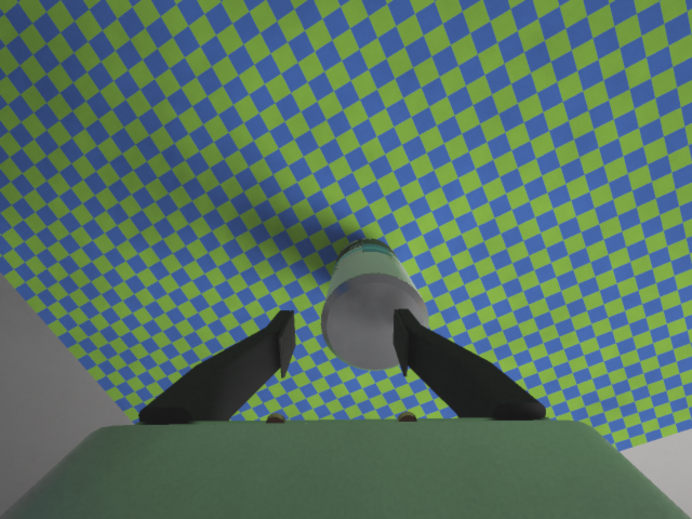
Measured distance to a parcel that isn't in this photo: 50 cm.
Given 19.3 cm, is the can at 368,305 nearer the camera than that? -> yes
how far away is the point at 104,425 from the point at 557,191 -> 181.5 cm
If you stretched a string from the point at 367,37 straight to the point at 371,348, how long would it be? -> 25 cm
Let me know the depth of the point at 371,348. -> 16 cm
